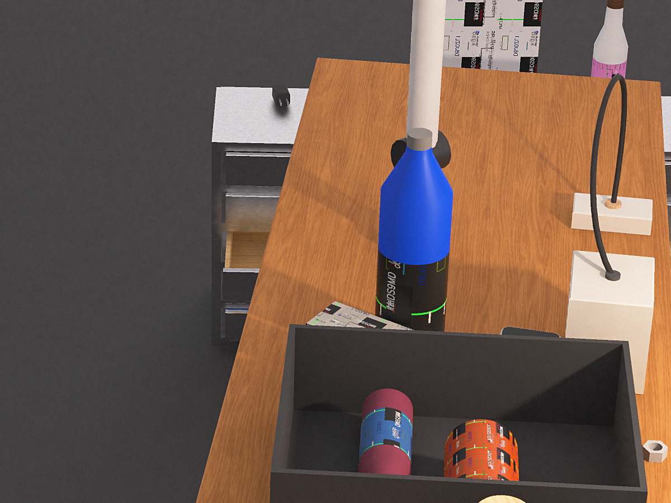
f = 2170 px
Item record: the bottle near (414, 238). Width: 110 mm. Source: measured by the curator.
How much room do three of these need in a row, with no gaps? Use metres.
0.33 m
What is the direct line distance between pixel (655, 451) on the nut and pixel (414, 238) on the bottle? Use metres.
0.49 m
